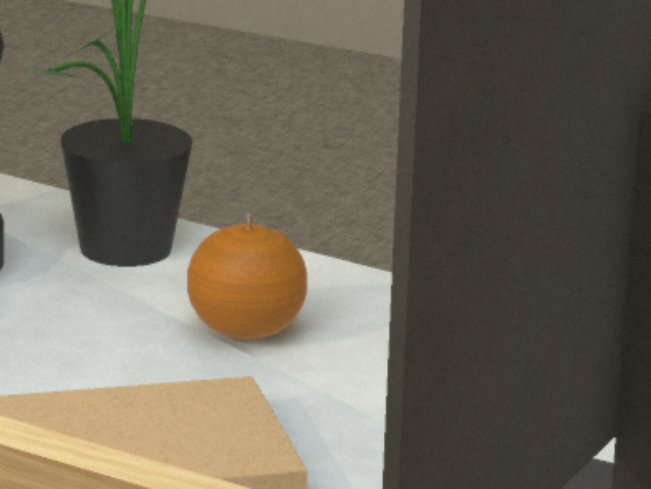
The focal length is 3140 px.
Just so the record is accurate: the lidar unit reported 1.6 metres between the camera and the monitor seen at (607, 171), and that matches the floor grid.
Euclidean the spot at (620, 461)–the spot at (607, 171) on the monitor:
0.18 metres
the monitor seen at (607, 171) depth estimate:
1.6 metres
